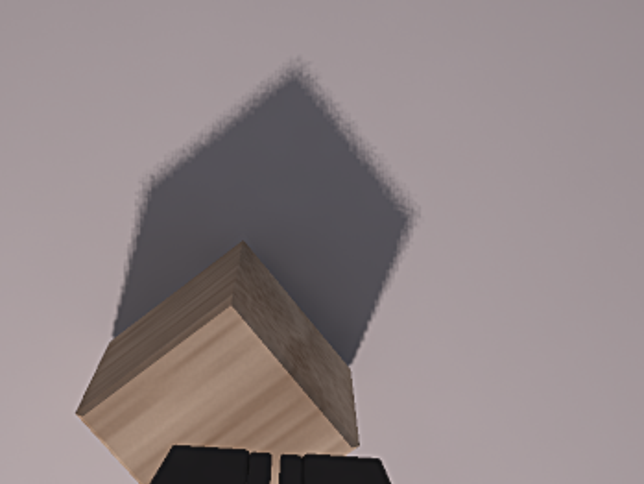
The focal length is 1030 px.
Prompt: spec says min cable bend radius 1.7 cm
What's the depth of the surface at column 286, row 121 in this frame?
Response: Maybe 22.6 cm.

